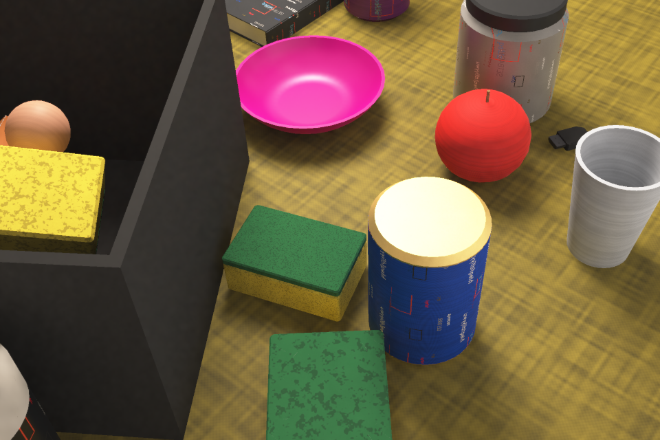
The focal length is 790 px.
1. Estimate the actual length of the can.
The span of the can along its longest direction is 12.5 centimeters.
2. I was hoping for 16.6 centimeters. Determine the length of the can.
The longest visible dimension of the can is 12.5 centimeters.
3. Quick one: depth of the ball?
The z-distance from the camera to the ball is 48.8 centimeters.
